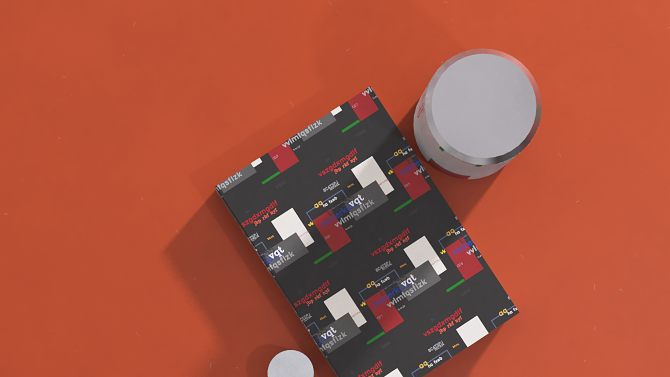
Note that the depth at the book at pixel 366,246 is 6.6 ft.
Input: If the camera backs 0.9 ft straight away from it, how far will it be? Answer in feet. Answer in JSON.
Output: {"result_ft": 7.5}
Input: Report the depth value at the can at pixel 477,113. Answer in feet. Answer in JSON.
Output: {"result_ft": 6.3}
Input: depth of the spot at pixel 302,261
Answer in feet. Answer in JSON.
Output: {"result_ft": 6.6}
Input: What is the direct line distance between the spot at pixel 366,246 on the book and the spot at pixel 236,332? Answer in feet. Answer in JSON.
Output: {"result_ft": 0.5}
